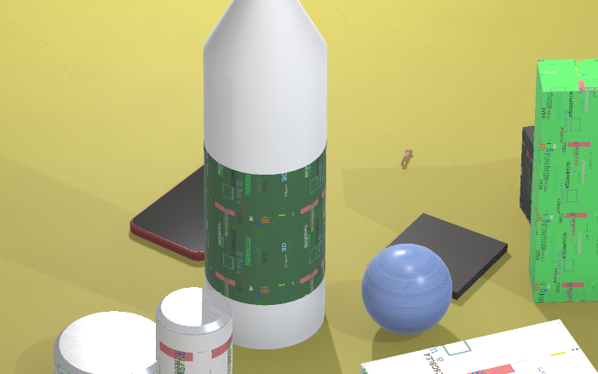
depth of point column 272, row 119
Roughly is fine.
Approximately 11 feet

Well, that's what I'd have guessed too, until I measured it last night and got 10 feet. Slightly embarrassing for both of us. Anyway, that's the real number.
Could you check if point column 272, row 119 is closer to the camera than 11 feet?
Yes

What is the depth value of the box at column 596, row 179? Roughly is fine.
Approximately 10 feet

